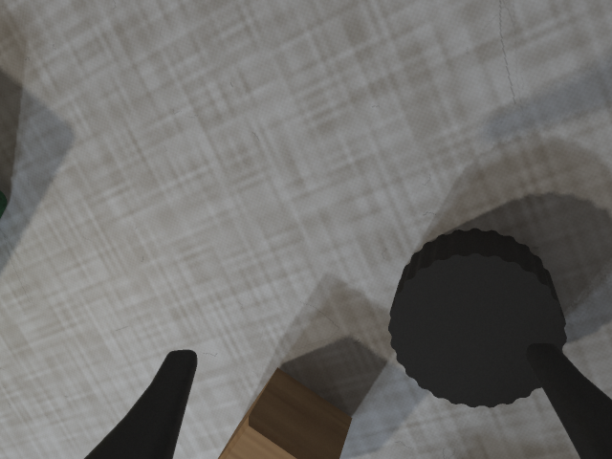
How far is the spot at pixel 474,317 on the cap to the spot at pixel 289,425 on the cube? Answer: 0.062m
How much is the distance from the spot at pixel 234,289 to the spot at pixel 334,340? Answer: 0.035m
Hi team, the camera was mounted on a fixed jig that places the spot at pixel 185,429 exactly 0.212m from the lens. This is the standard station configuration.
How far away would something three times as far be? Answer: 0.636m
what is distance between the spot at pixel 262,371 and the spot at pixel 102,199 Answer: 0.079m
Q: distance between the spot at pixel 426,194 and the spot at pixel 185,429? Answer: 0.126m
